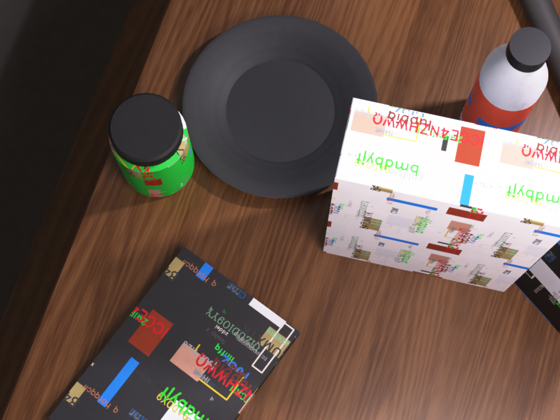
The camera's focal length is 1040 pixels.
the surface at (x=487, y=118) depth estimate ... 82.5 cm.
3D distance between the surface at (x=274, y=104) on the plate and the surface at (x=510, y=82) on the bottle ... 21.8 cm.
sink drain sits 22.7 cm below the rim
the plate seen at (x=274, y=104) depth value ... 89.6 cm.
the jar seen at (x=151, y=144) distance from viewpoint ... 79.1 cm.
